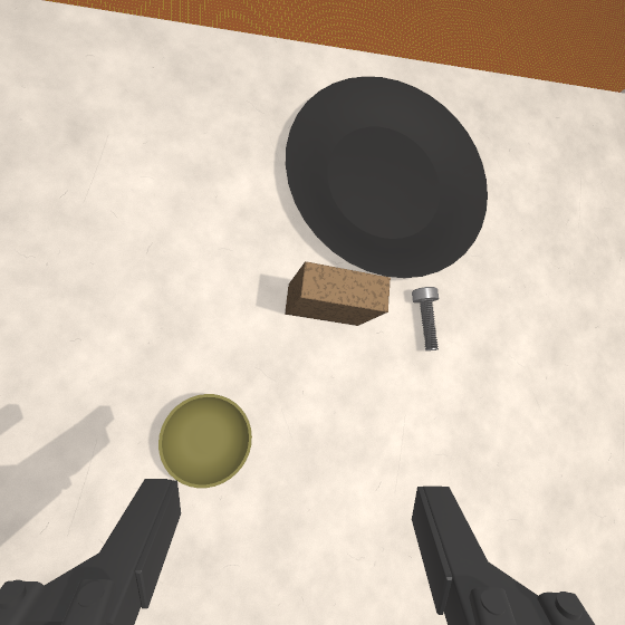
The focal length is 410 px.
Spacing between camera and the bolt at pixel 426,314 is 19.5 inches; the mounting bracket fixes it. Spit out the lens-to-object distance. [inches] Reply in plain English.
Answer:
Depth: 19.5 inches.
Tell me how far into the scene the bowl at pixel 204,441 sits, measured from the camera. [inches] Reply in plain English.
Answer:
16.6 inches from the camera.
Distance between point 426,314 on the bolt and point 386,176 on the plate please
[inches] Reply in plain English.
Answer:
7.5 inches
